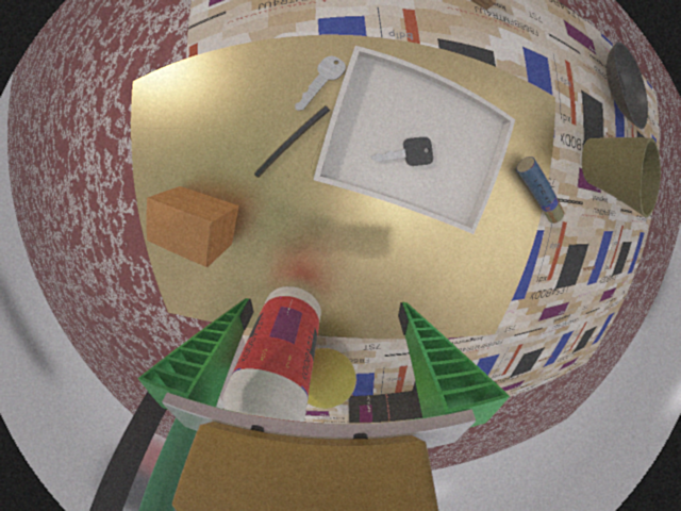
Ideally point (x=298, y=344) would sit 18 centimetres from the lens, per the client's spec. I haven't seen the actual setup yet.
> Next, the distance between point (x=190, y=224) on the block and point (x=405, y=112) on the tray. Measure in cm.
I'd say 17.3 cm.
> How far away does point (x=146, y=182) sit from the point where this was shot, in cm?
Roughly 17 cm.
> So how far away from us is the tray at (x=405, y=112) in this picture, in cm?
Somewhere near 14.3 cm.
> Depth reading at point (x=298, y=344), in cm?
I'd estimate 15.8 cm.
